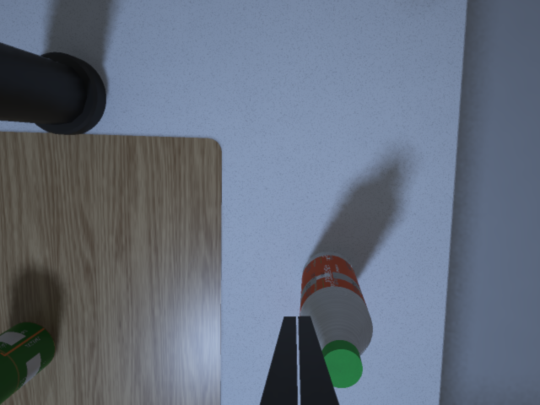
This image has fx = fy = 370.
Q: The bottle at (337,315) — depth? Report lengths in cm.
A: 29.7 centimetres
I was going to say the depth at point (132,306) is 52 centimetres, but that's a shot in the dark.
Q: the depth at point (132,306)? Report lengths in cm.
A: 48 centimetres
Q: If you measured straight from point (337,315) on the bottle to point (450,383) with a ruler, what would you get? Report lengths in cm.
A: 104 centimetres
